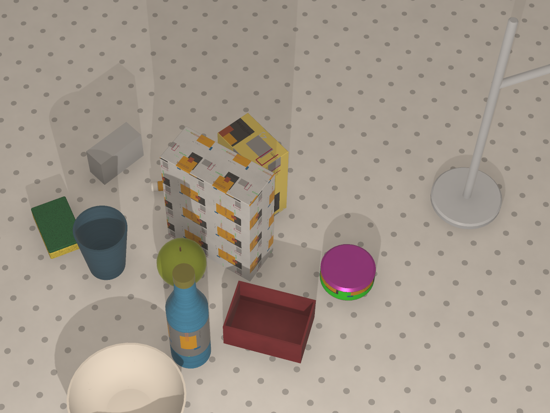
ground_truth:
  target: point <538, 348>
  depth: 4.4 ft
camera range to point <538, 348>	4.4 ft
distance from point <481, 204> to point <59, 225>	1.6 ft
